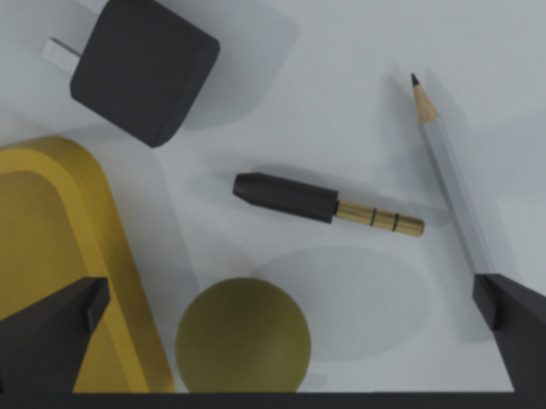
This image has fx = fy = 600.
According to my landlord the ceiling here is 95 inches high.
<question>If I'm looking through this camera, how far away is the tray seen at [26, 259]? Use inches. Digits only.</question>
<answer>9.3</answer>
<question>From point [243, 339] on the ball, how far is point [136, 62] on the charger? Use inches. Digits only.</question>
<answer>3.5</answer>
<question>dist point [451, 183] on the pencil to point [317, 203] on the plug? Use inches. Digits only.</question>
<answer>1.7</answer>
